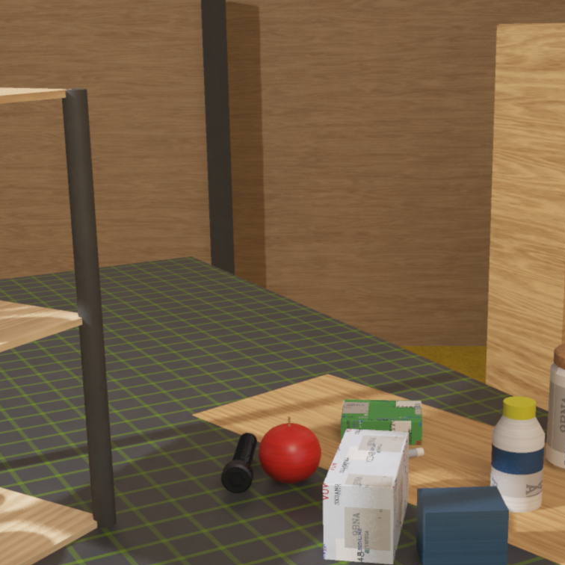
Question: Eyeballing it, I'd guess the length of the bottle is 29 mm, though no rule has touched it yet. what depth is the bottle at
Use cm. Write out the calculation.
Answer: Actual size ≈ 10.9 cm
Edge pixels: (515, 512), (519, 397)
Size in the image = √((519 − 515)² + (512 − 397)²) = 115 px
Focal length ≈ 1100 px
Distance = focal length × actual size ÷ size in the image = 1100 × 10.9 ÷ 115 = 104.3 cm
